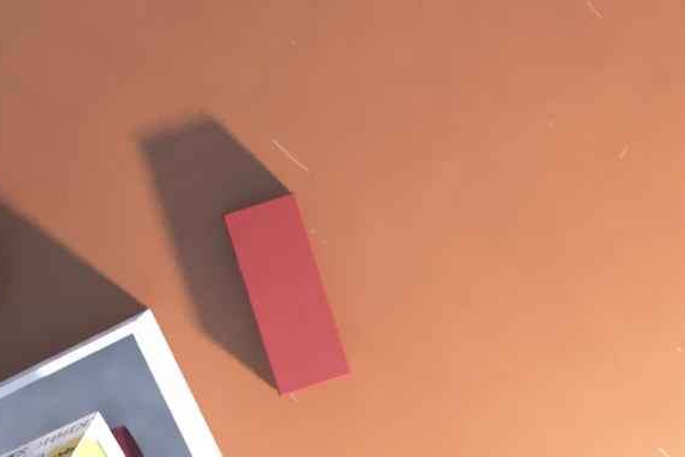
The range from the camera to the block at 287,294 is 94 cm.
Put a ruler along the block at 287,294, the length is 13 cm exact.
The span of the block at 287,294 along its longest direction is 13 cm.
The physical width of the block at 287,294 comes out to 5 cm.
